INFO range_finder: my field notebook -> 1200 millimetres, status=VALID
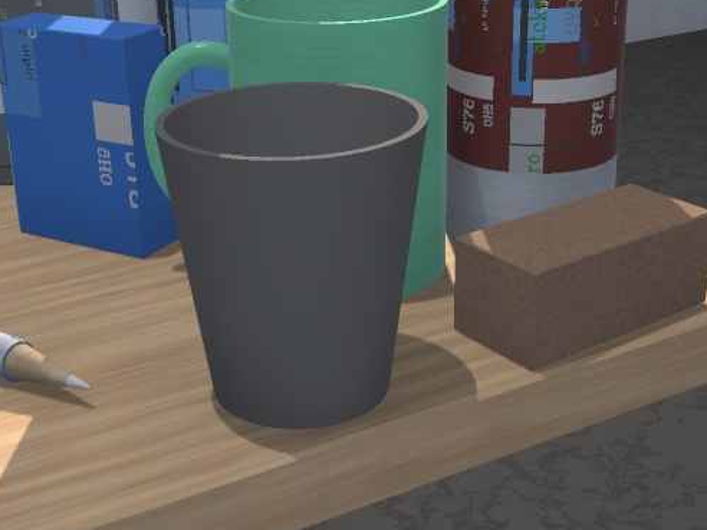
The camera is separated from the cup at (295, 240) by 361 millimetres.
